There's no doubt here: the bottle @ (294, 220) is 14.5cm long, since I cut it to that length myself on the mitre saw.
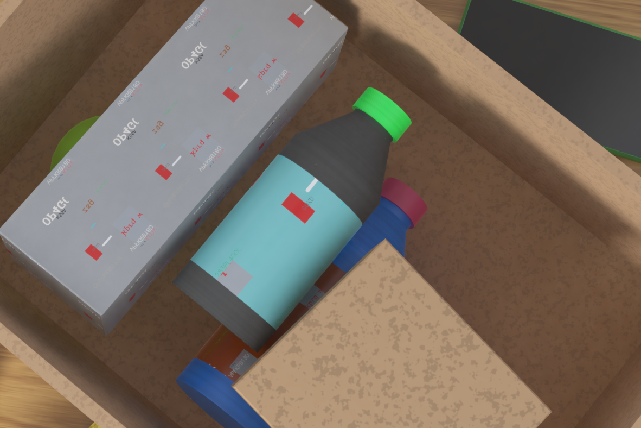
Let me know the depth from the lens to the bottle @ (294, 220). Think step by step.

Real size ≈ 14.5 cm (your figure)
Edges: (214, 317), (392, 101)
Size in the image = √((392 − 214)² + (317 − 101)²) = 280 px
Focal length ≈ 1460 px
Depth = focal length × real size ÷ size in the image = 1460 × 14.5 ÷ 280 = 75.6 cm
